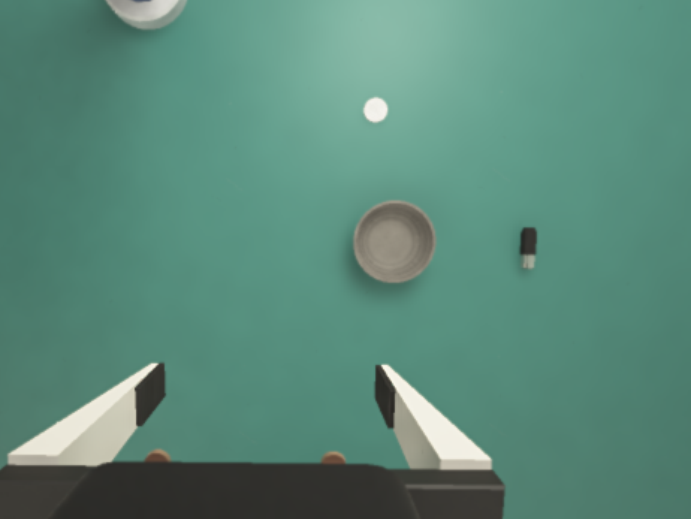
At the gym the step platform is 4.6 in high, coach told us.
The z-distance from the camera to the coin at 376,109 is 18 in.
